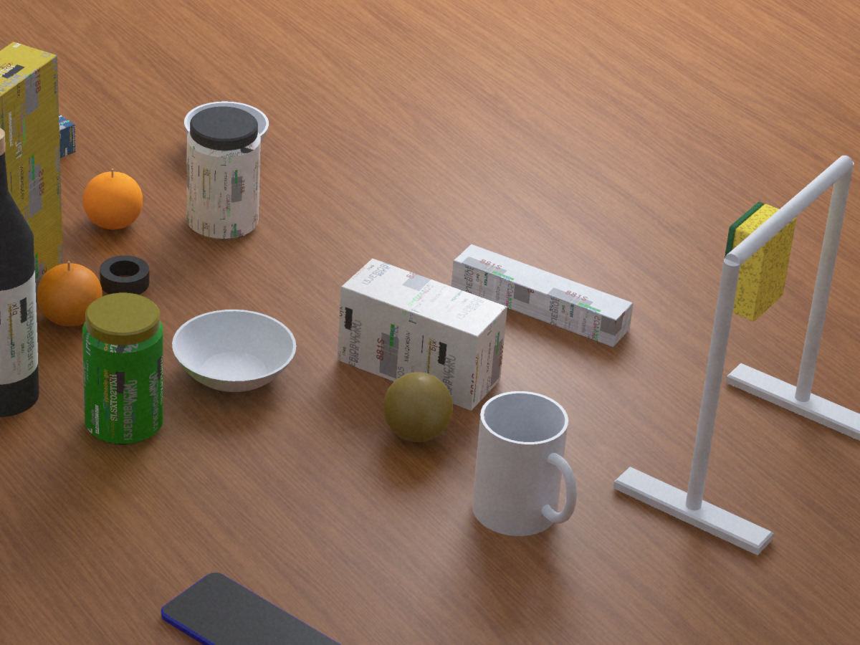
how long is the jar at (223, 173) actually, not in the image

Along its longest axis, the jar at (223, 173) measures 0.15 m.

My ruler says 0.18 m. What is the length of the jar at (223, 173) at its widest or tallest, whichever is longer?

The overall length of the jar at (223, 173) works out to 0.18 m.

